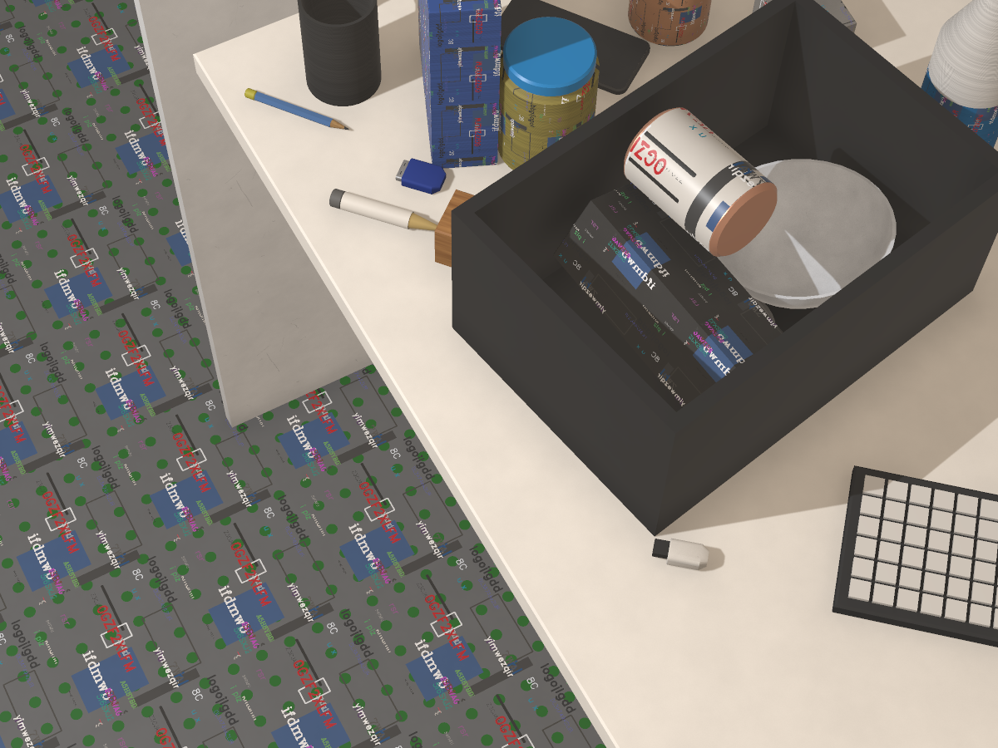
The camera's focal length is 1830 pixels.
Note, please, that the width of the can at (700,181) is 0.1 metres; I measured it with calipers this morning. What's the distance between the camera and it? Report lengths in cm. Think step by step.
True size = 10.0 cm (your figure)
Edge pixels: (669, 216), (729, 146)
Size in the image = sqrt((729 - 669)^2 + (216 - 146)^2) = 92 px
Depth = focal length * true size / size in the image = 1830 * 10.0 / 92 = 198.9 cm
